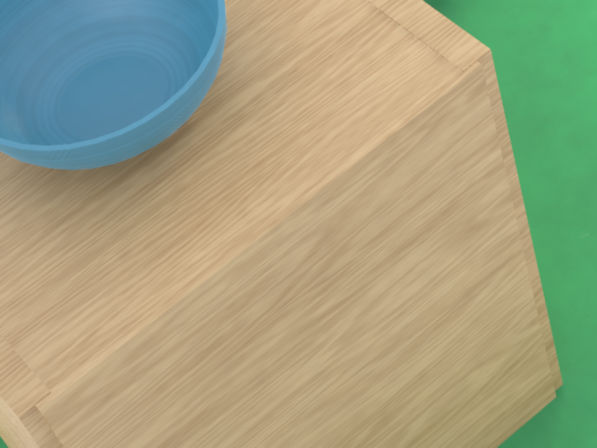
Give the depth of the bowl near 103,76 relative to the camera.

87.1 cm

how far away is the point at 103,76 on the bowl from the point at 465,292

22 cm

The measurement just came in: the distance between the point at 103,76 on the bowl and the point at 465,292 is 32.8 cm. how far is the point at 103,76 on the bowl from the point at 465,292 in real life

32.8 cm

